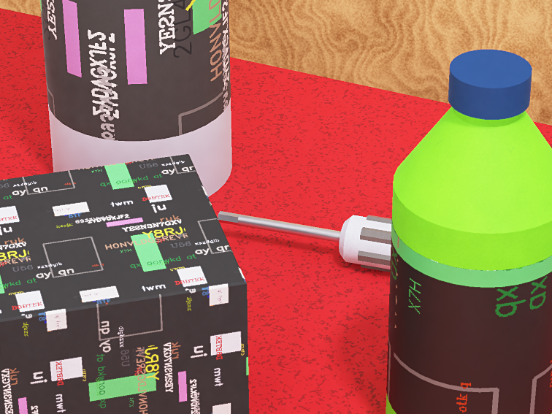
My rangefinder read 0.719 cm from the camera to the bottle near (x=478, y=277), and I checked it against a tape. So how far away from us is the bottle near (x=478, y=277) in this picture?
That 0.719 cm doesn't fit this picture. I'd estimate 0.719 m.
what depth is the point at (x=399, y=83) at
It's 1.258 m away.
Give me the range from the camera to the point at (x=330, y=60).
Depth: 1.272 m.
